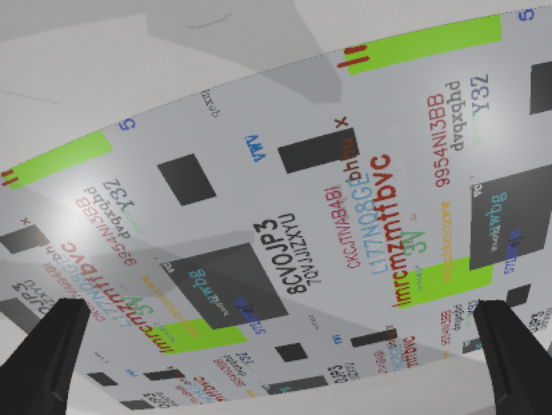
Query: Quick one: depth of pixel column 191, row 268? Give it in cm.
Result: 17.7
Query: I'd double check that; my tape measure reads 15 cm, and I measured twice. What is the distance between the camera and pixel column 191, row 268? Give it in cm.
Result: 15
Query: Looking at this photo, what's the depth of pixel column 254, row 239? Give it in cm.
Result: 14.1
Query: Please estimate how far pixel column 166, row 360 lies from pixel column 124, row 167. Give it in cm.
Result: 11.6
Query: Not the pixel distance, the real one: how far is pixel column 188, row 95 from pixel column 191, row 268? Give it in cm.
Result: 6.7
